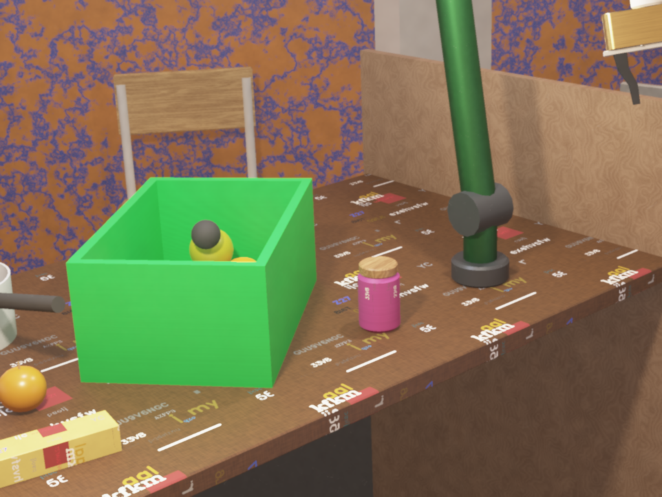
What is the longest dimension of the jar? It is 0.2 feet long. 0.2 feet
